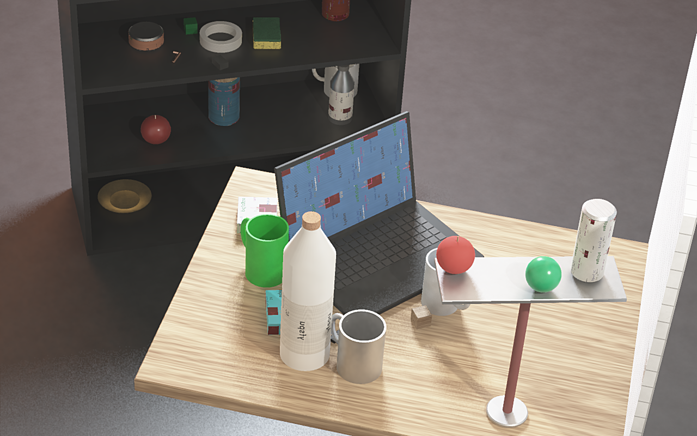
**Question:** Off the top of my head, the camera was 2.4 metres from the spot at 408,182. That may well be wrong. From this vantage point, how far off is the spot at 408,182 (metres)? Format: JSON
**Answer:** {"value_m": 3.07}

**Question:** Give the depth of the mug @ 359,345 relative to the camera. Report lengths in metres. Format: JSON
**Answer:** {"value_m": 2.66}

